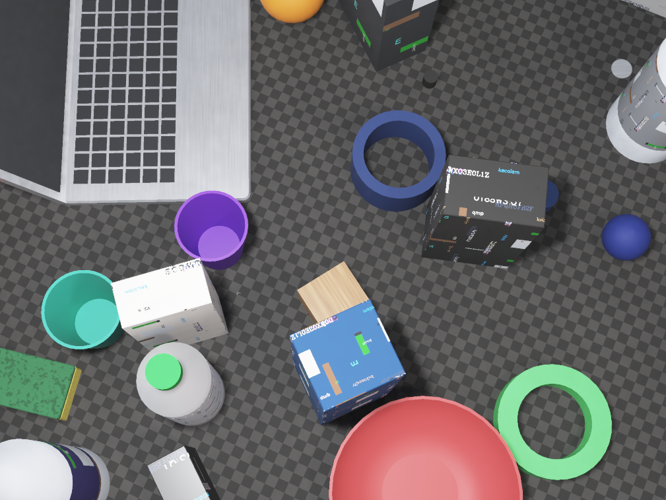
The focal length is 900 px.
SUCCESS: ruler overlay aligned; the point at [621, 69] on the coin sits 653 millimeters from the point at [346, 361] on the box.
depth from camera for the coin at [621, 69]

Approx. 1305 millimeters.

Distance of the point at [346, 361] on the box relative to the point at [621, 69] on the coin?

653 millimeters.

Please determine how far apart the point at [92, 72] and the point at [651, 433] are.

Approx. 902 millimeters.

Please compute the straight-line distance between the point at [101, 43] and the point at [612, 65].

Approx. 730 millimeters.

